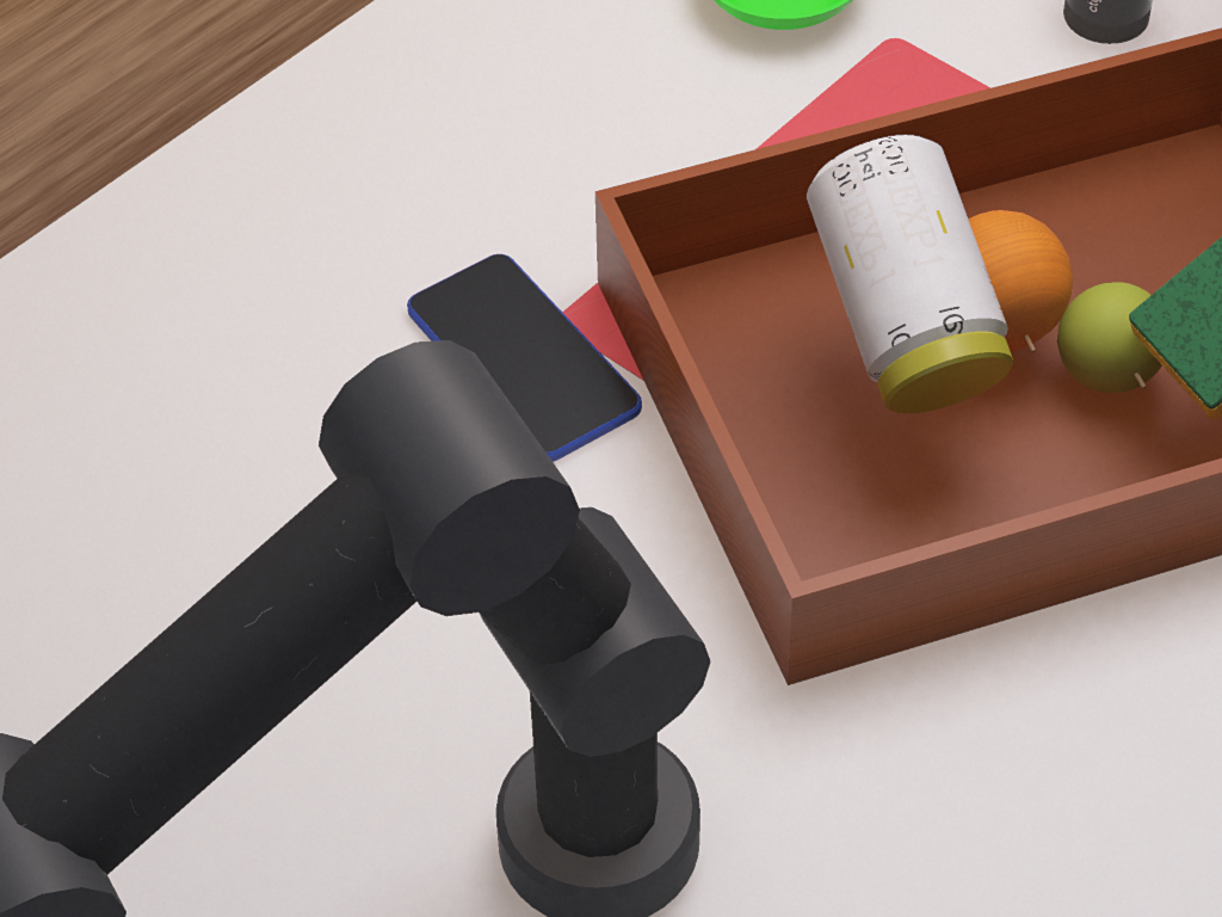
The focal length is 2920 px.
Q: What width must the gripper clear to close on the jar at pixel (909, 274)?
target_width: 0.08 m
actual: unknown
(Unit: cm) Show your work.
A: Distance from the camera ~ 153.1 cm
Edge pixels: (842, 297), (978, 249)
Span in pixels = sqrt((978 - 842)**2 + (297 - 249)**2) = 144 px
Physical span = distance from the camera * span in pixels / focal length = 153.1 * 144 / 2920 = 7.6 cm
